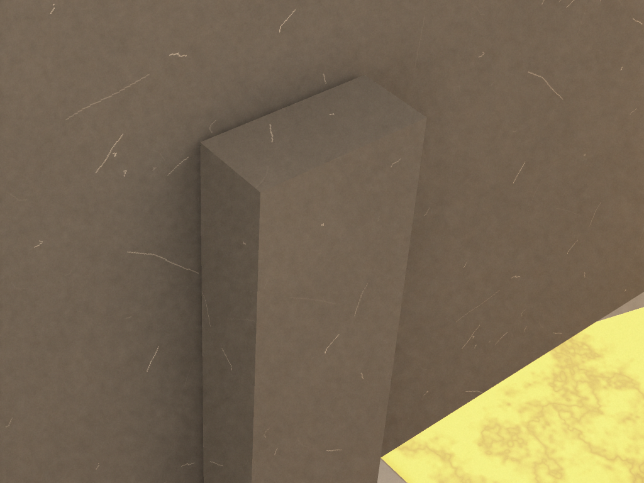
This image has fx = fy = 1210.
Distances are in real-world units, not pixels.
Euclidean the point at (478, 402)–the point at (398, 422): 16.7 cm.
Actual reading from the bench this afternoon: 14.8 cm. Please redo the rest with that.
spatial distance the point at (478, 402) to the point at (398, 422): 14.8 cm.
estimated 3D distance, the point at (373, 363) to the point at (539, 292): 11.7 cm.
